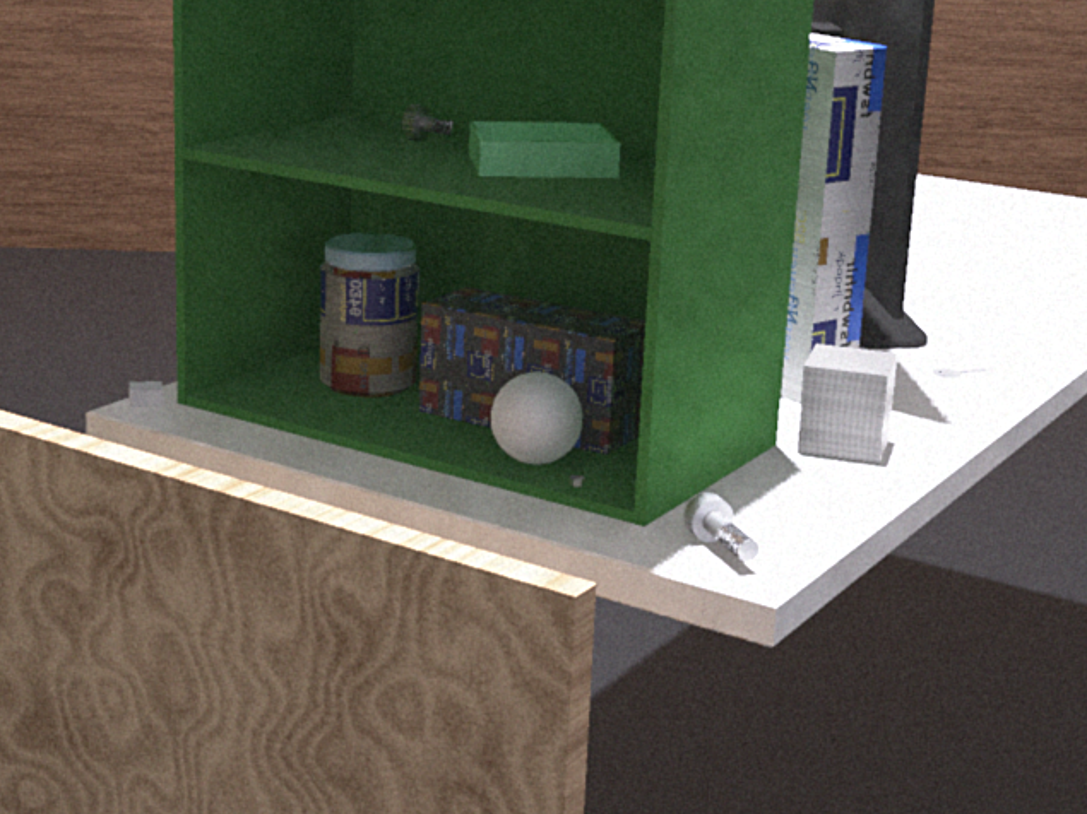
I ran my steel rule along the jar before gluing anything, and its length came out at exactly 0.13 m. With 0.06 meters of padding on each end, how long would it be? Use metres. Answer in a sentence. It works out to 0.25 meters.
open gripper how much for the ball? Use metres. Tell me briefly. 0.06 meters
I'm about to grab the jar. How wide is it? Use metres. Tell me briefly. 0.08 meters
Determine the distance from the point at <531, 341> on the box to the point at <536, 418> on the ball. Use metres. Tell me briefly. 0.09 meters
